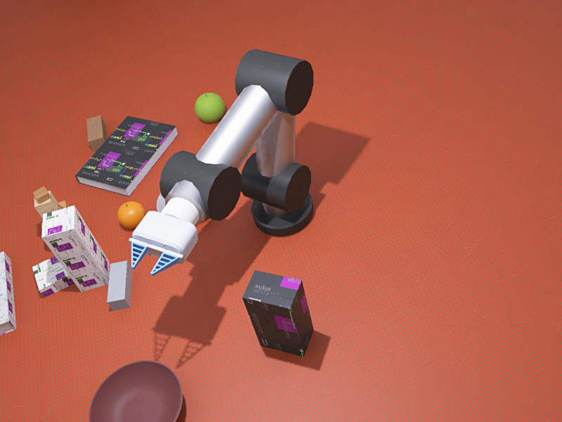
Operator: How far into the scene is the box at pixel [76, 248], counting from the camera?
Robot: ~1272 mm.
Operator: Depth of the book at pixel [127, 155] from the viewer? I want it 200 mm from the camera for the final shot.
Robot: ~1613 mm.
